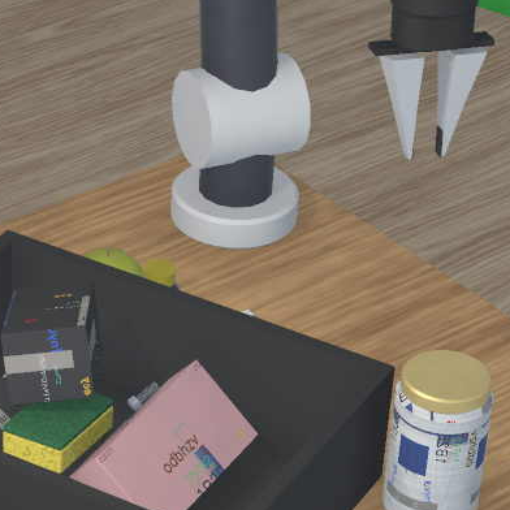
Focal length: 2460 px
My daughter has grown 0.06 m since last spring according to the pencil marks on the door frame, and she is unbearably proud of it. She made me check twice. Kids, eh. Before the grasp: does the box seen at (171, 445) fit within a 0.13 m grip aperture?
Yes
